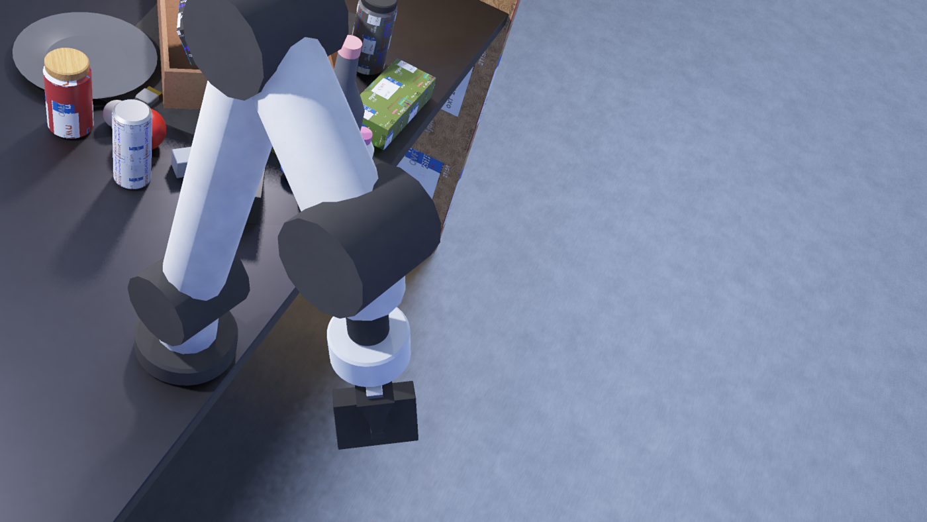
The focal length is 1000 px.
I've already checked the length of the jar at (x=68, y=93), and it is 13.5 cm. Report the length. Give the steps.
Actual span ≈ 13.5 cm, as given
No estimate is needed, so the answer is 13.5 cm.
